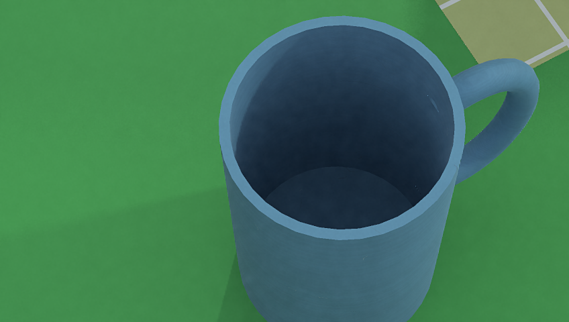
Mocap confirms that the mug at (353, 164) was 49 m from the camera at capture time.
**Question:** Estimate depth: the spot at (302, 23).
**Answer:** ~39.9 cm

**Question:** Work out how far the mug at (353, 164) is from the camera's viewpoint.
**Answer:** I think there's been a mix-up: it looks like 49 cm, not 49 m.

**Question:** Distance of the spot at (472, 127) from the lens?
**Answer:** ~50.2 cm

